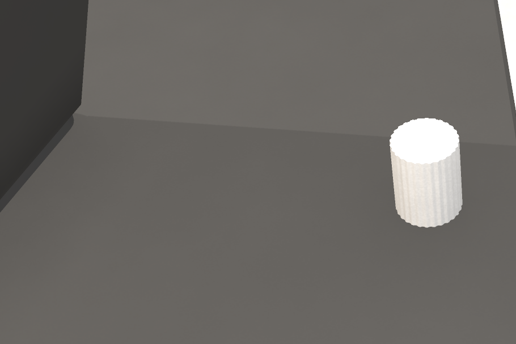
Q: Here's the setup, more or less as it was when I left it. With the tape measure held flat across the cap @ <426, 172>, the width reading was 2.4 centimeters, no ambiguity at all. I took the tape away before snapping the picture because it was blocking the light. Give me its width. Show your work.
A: Real span = 2.4 cm (your figure)
So the width is 2.4 cm.
